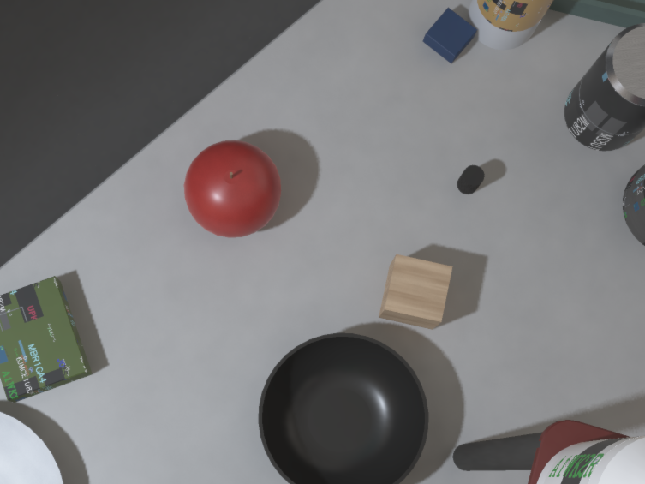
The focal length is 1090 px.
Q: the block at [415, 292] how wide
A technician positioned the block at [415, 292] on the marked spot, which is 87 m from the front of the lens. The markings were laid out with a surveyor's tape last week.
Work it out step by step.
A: 87 m can't be right, so I'll go by the picture.
Distance ≈ 86.6 cm
Opposite edges: (386, 285), (446, 298)
Size in the image = √((446 - 386)² + (298 - 285)²) = 61 px
Actual size = distance · size in the image / focal length = 86.6 · 61 / 1090 = 4.8 cm
